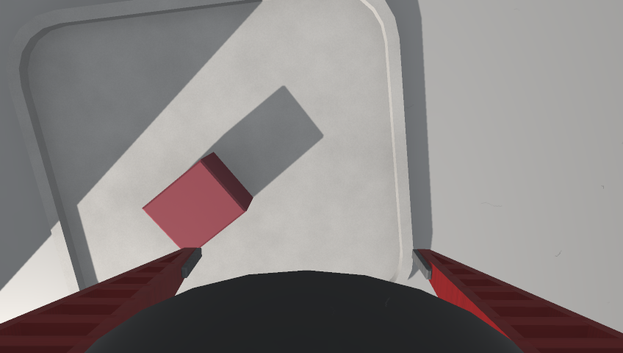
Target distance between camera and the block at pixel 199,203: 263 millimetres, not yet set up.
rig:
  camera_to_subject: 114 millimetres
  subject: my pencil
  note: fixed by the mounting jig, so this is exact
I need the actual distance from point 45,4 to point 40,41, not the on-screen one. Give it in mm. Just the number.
23
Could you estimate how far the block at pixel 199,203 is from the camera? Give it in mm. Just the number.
215
